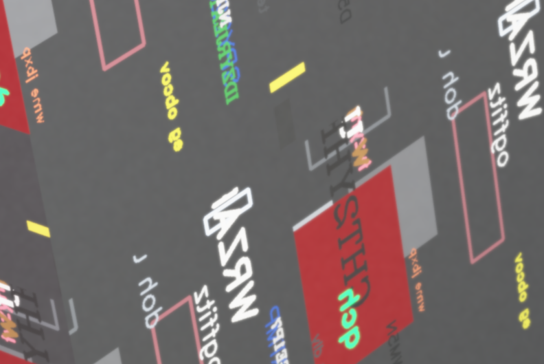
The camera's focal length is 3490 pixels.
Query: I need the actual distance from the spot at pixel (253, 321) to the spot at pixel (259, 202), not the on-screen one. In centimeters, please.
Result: 2.6 centimeters
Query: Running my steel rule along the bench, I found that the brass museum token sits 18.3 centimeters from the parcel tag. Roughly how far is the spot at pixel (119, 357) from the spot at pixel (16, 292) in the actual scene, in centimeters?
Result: 2.5 centimeters
